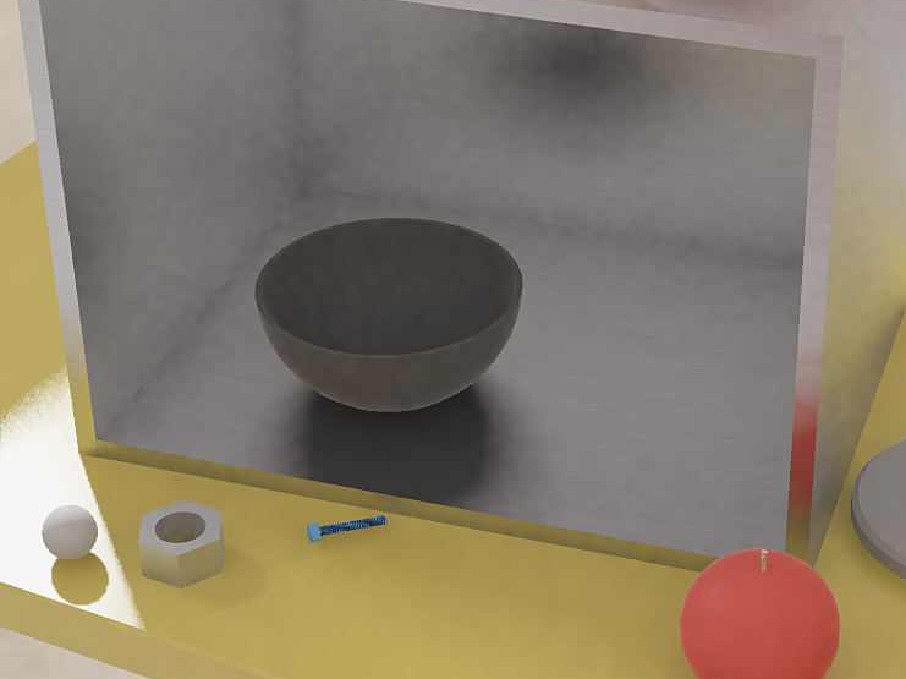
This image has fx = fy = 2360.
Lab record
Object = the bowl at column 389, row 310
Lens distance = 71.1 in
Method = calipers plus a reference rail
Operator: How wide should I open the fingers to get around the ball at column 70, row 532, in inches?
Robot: 1.4 in
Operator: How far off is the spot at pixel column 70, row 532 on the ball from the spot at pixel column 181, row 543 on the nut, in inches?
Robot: 3 in
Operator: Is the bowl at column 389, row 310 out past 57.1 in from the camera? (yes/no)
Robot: yes
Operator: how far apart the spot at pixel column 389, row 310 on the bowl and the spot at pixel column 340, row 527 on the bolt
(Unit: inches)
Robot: 9.4 in
